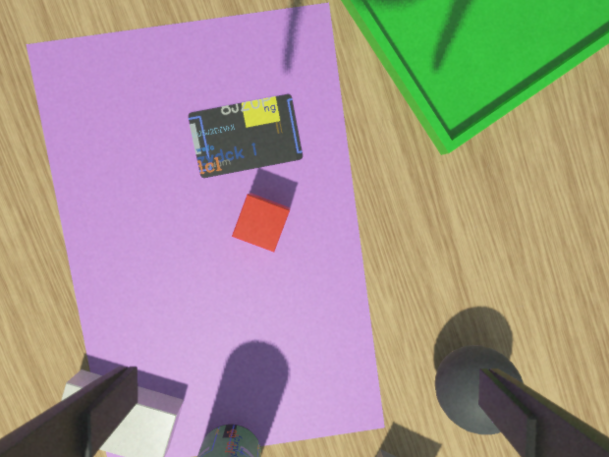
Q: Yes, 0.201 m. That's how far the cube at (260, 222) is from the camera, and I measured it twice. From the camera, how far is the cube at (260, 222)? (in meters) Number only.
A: 0.201
